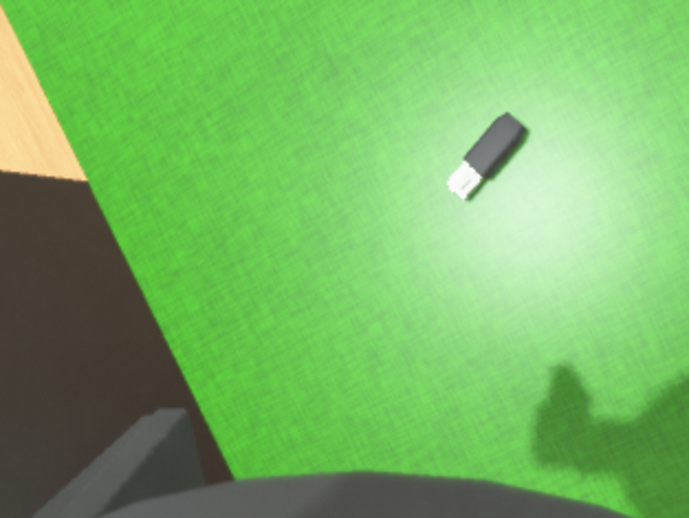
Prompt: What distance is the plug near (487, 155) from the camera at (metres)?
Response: 0.308 m

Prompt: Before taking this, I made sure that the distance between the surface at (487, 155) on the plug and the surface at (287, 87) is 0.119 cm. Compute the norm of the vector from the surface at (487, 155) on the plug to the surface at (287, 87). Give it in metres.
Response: It looks closer to 0.119 m, so I'd double-check that 0.119 cm.

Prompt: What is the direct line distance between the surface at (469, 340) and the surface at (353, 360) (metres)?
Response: 0.065 m

